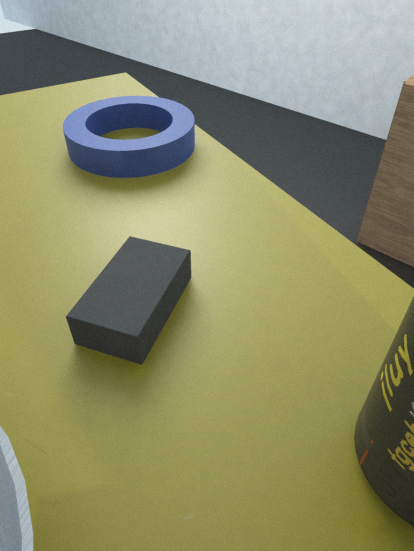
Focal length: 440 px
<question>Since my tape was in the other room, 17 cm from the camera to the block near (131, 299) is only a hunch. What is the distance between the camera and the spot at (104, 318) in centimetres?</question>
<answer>21.6 cm</answer>
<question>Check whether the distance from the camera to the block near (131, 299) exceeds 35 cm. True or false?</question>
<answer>false</answer>
